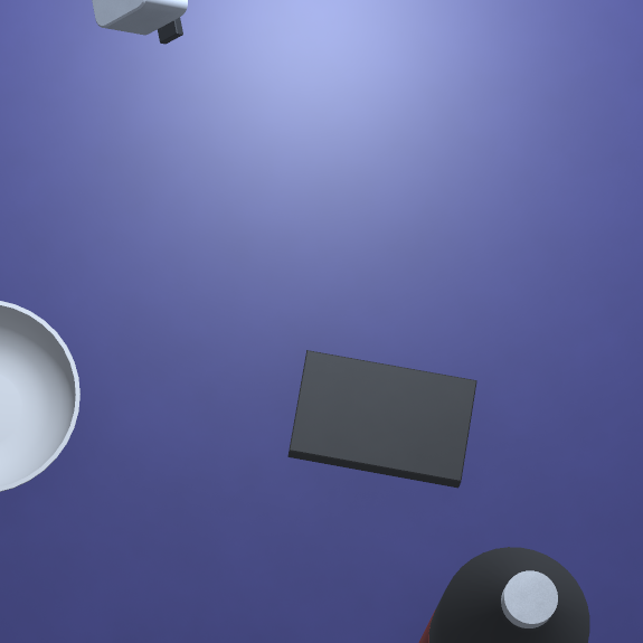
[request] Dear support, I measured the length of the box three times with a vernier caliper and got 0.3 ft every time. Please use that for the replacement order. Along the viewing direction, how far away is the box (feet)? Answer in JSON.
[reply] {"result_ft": 4.8}
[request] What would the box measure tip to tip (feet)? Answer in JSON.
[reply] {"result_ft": 0.3}
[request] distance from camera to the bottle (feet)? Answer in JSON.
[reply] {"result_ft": 4}
